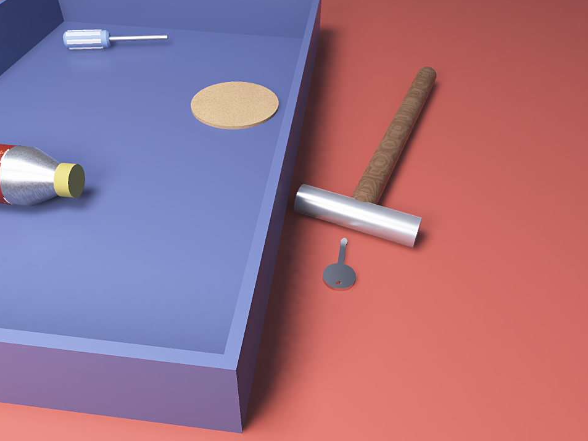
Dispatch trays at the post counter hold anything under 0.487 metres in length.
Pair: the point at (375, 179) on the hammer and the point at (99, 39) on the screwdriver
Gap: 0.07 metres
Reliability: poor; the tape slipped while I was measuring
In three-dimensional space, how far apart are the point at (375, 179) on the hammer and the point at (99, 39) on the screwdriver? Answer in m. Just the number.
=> 0.457
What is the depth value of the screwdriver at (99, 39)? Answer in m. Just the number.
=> 0.689
